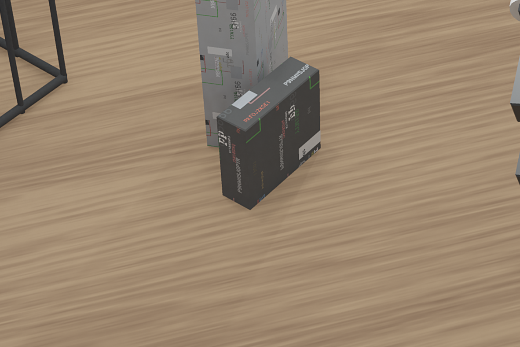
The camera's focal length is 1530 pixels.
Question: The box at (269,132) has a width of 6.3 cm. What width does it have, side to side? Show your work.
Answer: Physical size ≈ 6.3 cm, as given
There's nothing to calculate: the width is 6.3 cm.
